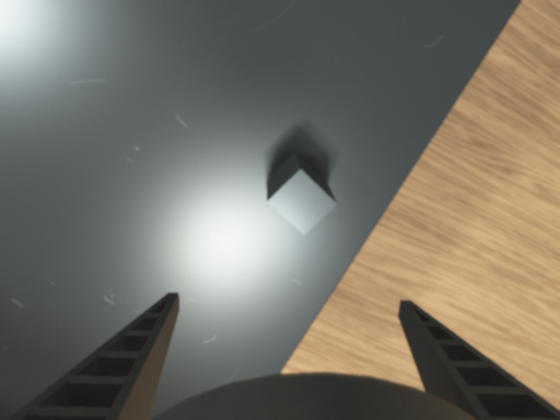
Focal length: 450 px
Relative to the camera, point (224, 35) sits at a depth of 0.374 m.
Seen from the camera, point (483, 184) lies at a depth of 1.176 m.
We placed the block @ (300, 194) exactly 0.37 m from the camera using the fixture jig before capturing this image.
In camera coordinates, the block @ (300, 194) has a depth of 0.37 m.
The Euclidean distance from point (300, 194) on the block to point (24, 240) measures 0.272 m.
